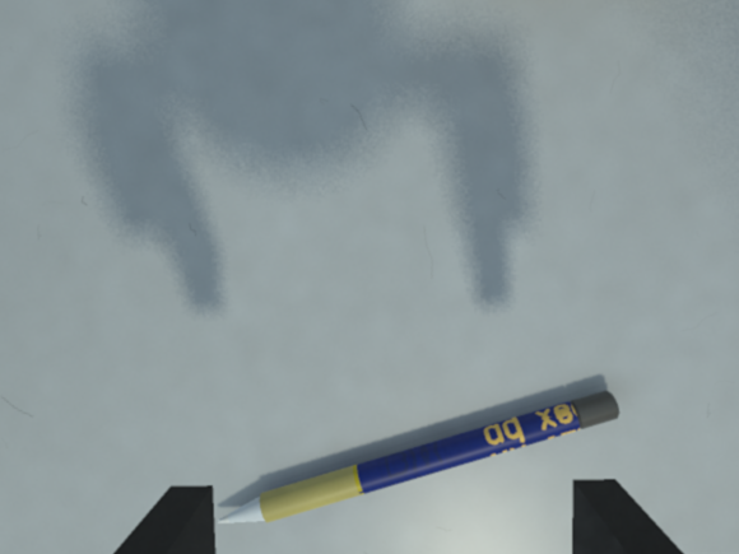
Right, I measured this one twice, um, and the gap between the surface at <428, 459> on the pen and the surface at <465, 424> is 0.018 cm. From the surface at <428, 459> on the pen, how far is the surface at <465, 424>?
About 0.018 meters, going by the photo. Is 0.018 cm a typo?
